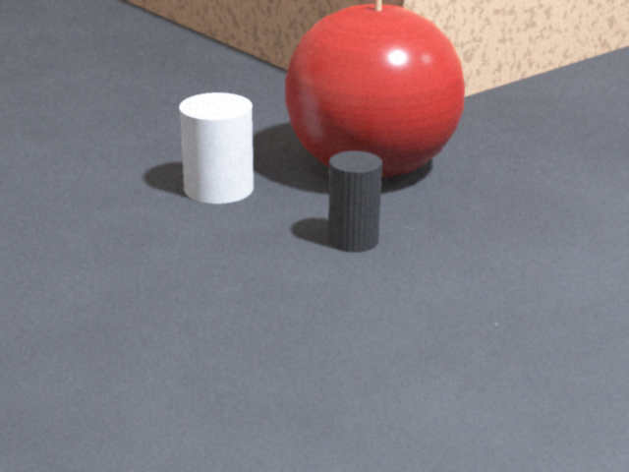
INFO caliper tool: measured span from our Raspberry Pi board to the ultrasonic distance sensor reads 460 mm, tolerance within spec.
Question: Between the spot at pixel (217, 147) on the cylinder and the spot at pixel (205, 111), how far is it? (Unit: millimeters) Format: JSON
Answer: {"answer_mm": 14}

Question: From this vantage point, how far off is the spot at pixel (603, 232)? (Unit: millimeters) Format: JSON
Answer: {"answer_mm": 370}

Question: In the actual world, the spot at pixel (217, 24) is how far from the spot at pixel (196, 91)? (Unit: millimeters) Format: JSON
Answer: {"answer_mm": 80}

